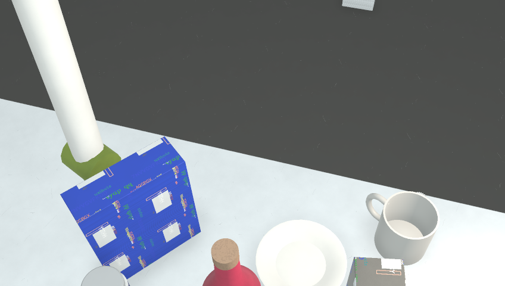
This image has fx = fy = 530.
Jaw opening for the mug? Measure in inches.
I'd estimate 3.7 inches.
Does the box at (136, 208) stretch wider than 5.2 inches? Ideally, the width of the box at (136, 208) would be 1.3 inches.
Yes.
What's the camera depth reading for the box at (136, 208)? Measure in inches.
30.1 inches.
